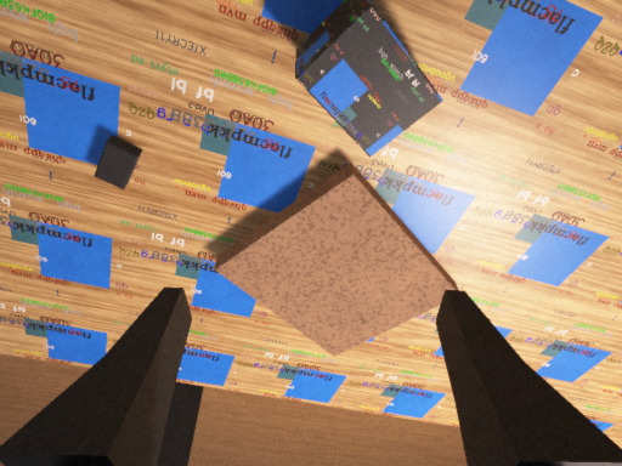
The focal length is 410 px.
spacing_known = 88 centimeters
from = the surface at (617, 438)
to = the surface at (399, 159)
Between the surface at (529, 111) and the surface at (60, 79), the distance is 45 centimeters.
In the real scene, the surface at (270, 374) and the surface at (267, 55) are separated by 52 centimeters, point to point.
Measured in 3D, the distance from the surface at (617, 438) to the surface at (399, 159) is 88 centimeters.
